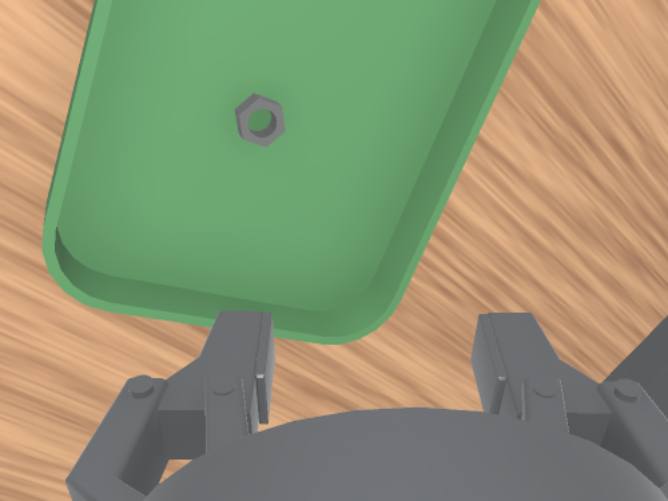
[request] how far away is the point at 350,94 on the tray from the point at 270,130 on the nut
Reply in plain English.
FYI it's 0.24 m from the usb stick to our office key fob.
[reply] 0.042 m
